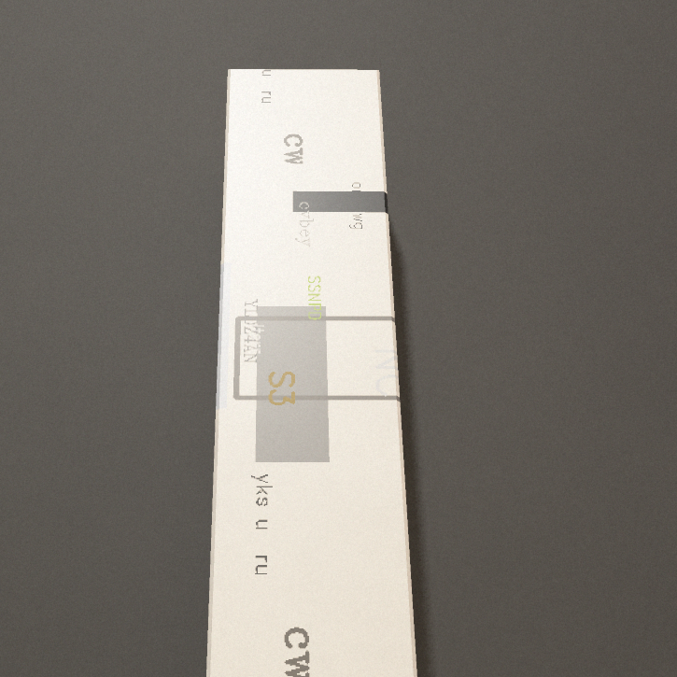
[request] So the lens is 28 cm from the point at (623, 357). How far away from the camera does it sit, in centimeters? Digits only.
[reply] 28
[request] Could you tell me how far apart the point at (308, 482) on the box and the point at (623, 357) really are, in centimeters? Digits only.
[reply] 8.9
